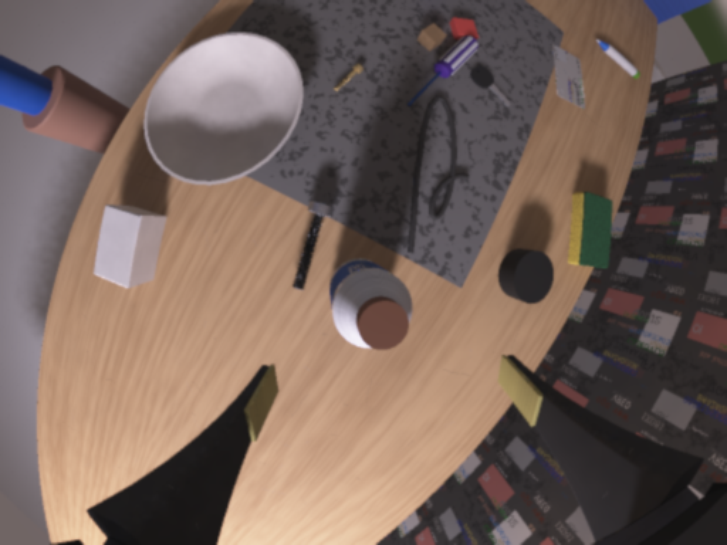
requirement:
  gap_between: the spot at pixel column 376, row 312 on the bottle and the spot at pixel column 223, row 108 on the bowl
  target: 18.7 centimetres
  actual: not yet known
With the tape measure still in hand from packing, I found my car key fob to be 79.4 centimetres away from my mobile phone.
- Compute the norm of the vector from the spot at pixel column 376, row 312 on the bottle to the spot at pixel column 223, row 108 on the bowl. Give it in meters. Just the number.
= 0.238
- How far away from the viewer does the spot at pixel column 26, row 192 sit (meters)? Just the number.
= 0.882
